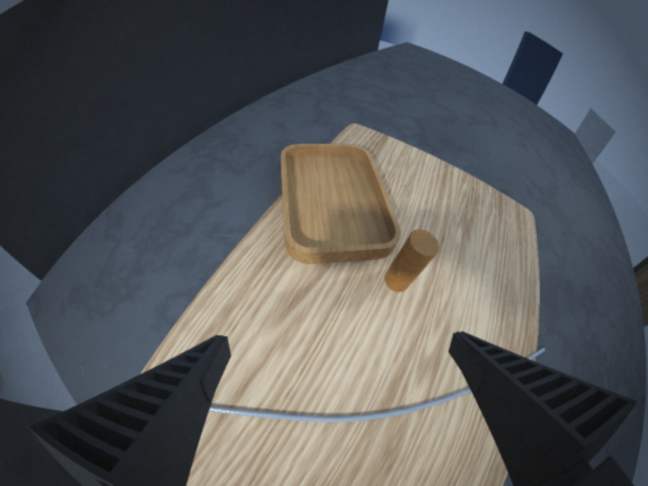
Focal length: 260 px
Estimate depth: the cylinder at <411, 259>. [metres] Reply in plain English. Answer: I'd say 0.205m.
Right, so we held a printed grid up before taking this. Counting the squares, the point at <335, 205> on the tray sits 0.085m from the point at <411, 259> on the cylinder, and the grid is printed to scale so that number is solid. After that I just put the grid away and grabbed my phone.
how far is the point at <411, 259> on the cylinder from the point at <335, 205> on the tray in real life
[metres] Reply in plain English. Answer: It comes to 0.085m.
